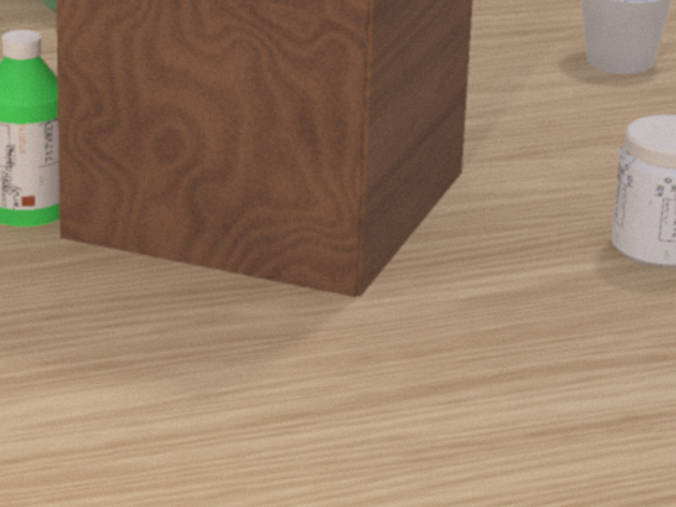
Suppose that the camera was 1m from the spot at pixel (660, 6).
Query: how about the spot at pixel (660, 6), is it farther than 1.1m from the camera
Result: No.
